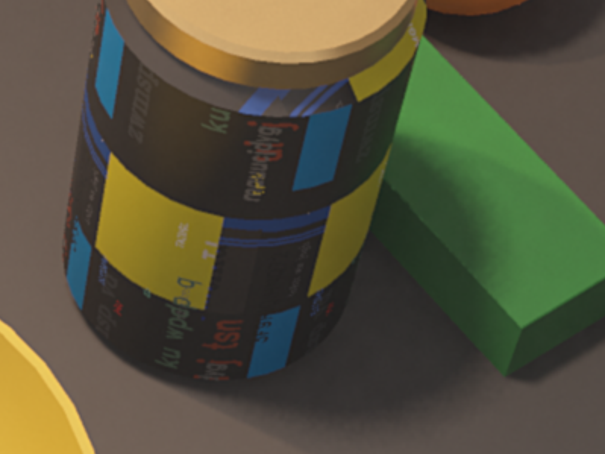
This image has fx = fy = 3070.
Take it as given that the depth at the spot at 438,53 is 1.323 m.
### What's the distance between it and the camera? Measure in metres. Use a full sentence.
The range from the camera to the spot at 438,53 is 1.323 m.

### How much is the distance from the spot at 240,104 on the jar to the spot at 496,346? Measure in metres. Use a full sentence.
The vector from the spot at 240,104 on the jar to the spot at 496,346 has a length of 0.214 m.

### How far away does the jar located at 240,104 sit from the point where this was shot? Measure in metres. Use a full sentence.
The range from the camera to the jar located at 240,104 is 1.103 m.

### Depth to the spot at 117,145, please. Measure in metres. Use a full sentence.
Seen from the camera, the spot at 117,145 lies at a depth of 1.156 m.

